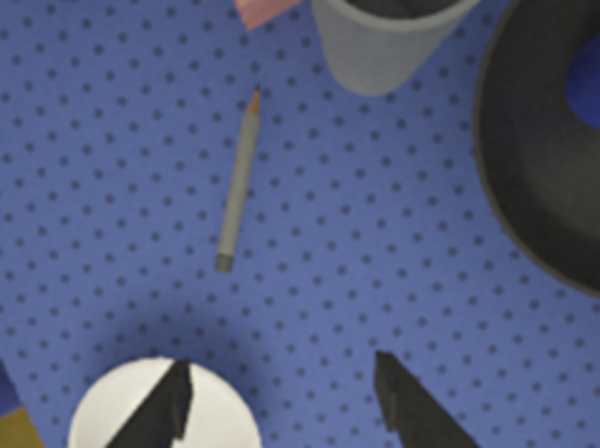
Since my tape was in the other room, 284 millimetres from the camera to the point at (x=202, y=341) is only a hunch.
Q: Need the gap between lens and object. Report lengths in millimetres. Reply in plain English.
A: Roughly 246 millimetres from the viewpoint.
